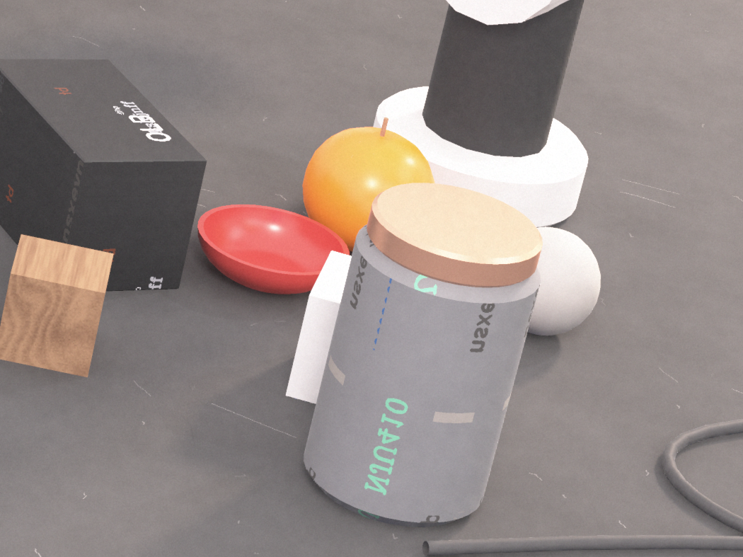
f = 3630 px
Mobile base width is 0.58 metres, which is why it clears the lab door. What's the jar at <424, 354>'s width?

approximately 0.09 metres

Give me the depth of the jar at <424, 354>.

approximately 1.63 metres

